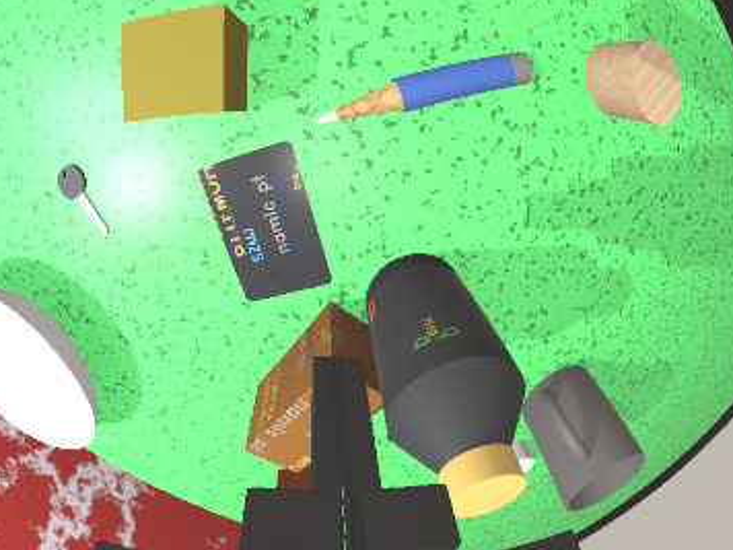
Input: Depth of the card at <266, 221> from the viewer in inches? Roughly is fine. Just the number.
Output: 7
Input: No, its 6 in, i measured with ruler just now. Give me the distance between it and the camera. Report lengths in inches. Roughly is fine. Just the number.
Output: 6
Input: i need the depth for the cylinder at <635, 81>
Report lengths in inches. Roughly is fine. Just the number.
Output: 4
